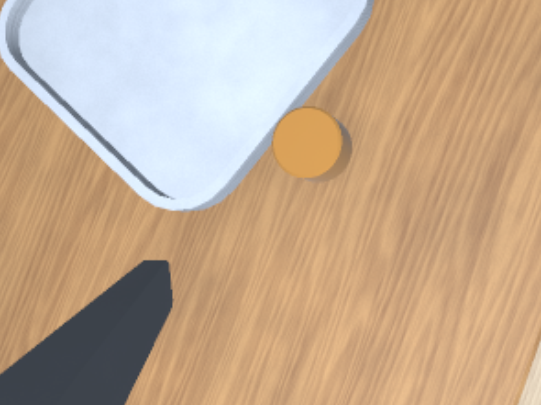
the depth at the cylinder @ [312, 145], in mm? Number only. 245
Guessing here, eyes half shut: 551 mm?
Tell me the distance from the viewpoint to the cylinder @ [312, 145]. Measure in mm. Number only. 245
